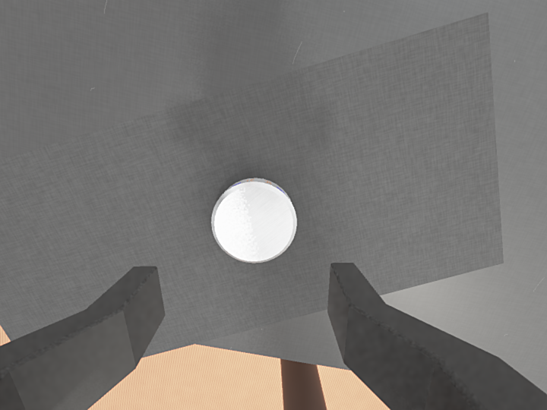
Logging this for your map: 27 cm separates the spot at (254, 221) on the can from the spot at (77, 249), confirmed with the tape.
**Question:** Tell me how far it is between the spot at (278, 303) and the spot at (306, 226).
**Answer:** Straight line: 13.3 cm.

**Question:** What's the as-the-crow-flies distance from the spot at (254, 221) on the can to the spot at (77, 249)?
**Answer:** It's 27 cm, as stated.

